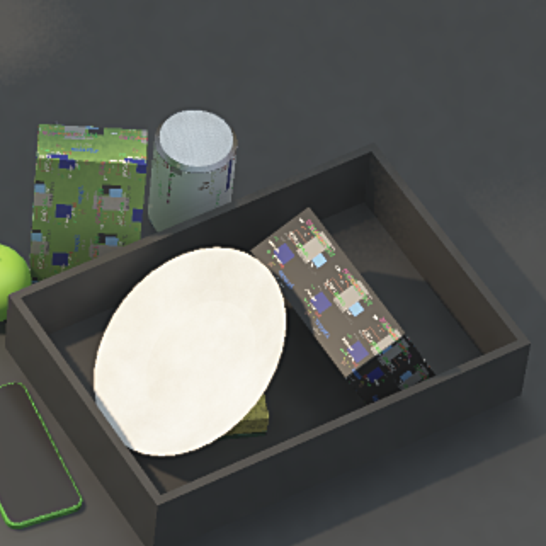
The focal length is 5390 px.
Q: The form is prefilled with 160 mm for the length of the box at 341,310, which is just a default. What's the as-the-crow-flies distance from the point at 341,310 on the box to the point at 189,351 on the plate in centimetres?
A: 14
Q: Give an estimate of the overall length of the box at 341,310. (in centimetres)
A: 18
